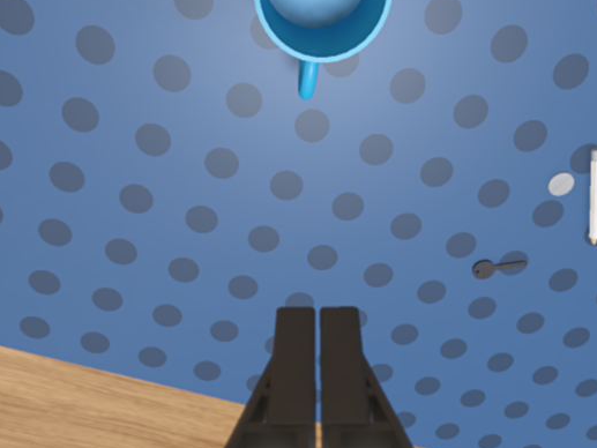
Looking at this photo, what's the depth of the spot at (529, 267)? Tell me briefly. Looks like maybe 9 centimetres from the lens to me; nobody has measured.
Around 56 centimetres.
